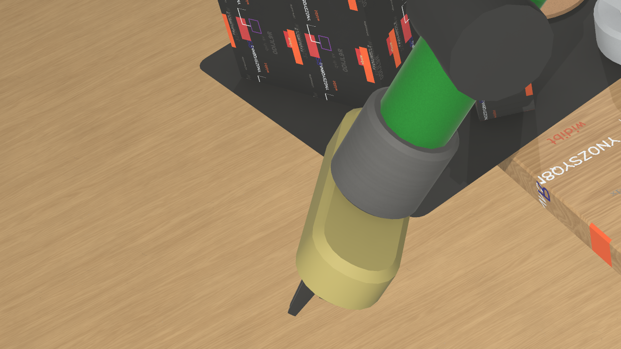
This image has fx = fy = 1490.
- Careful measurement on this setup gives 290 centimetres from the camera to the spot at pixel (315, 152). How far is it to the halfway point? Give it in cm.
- 145 centimetres
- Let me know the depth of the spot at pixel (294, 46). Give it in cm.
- Approximately 155.7 centimetres
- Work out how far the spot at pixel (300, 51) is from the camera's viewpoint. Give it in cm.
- Approximately 155.6 centimetres
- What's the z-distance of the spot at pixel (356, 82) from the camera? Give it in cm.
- Approximately 153.6 centimetres
